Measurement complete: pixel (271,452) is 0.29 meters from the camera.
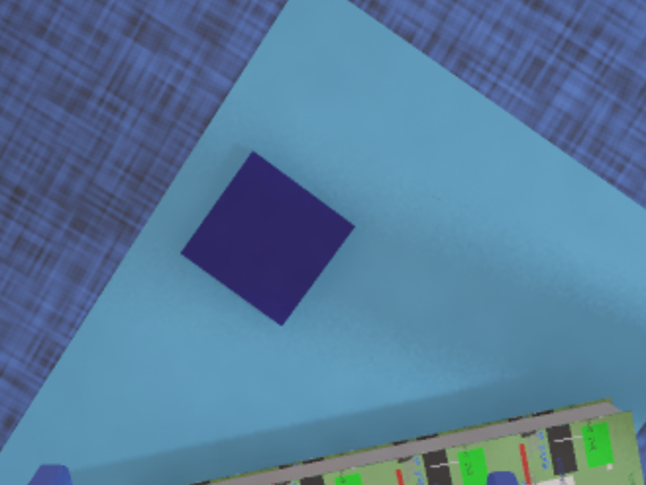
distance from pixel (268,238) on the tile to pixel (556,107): 0.137 meters.
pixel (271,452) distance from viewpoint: 0.29 meters.
